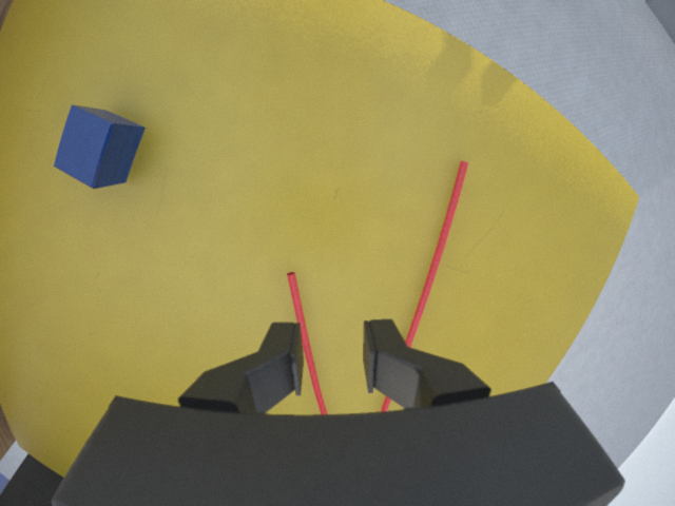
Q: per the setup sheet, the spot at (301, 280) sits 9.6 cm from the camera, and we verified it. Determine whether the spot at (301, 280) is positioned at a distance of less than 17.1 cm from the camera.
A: Yes
